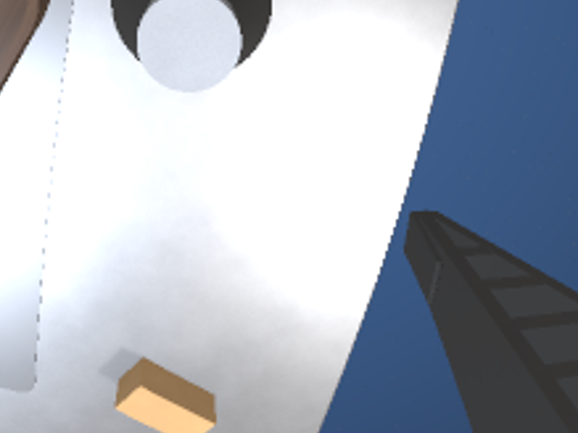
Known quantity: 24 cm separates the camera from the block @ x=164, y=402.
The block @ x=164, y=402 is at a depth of 24 cm.
